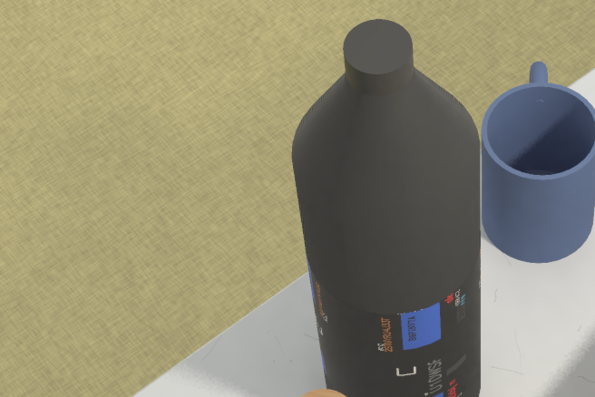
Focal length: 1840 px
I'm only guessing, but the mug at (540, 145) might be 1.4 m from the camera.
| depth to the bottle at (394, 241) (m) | 0.84 |
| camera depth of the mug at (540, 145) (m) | 1.094 |
